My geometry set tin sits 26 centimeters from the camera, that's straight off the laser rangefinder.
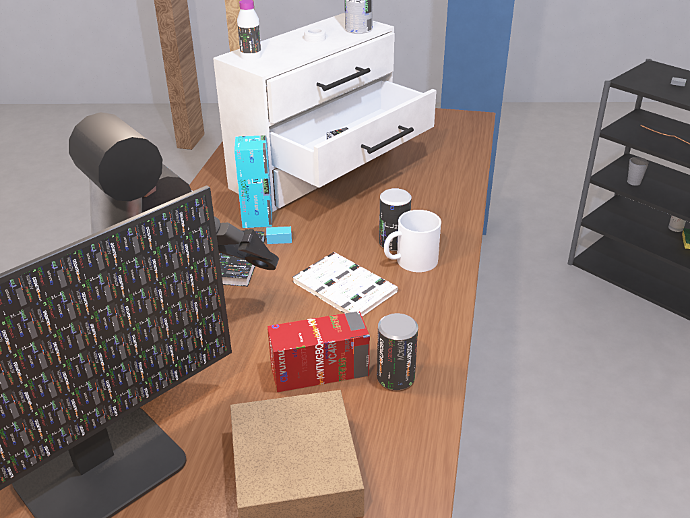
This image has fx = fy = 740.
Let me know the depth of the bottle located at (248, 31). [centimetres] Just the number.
158.8

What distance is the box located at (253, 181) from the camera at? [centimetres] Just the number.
161.3

